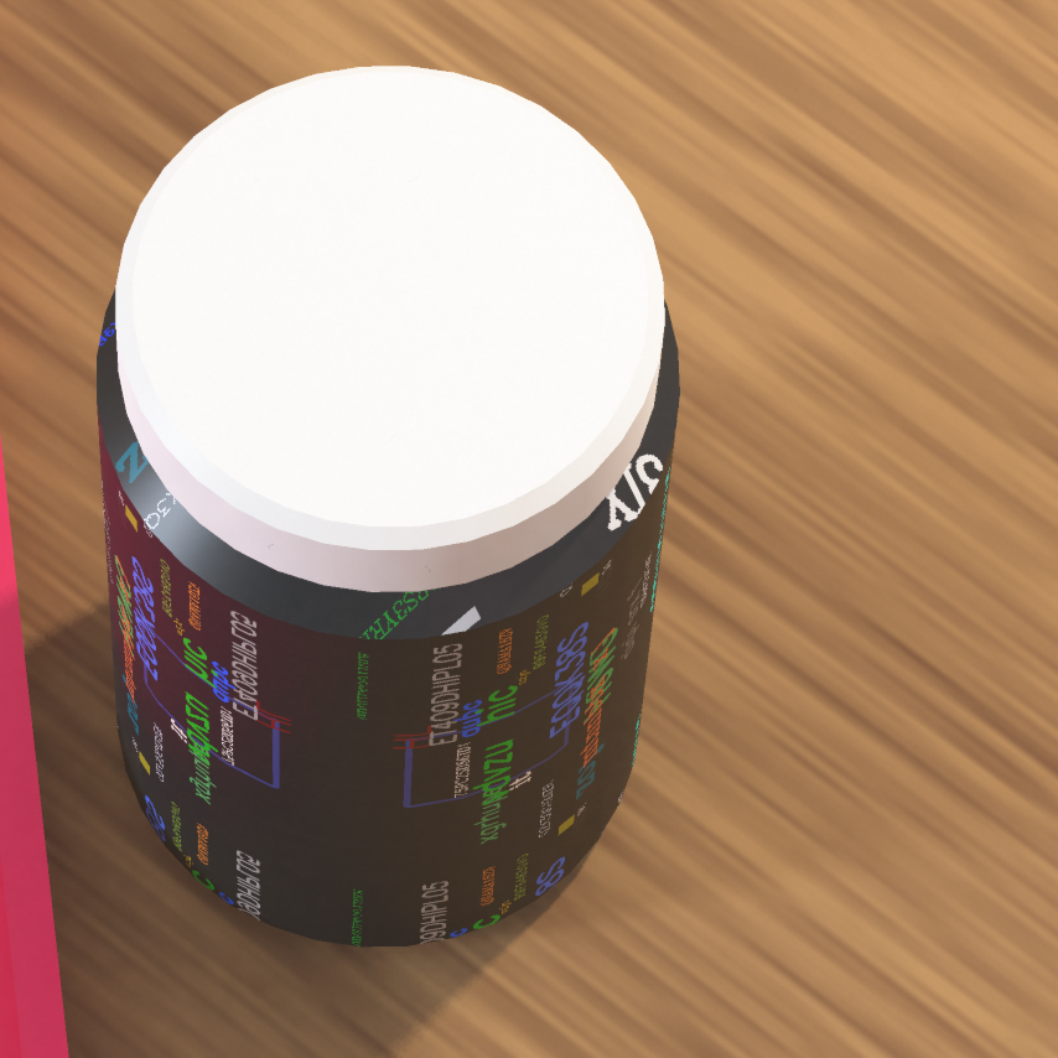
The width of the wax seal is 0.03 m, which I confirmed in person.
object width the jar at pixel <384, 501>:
0.07 m
